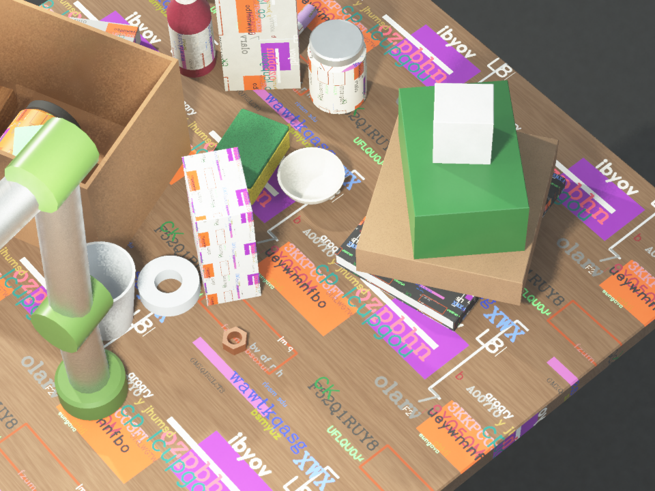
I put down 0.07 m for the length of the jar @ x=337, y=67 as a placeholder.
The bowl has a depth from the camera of 2.17 m.
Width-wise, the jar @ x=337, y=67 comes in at 0.07 m.
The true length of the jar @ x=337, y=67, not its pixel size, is 0.12 m.
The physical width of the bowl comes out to 0.08 m.
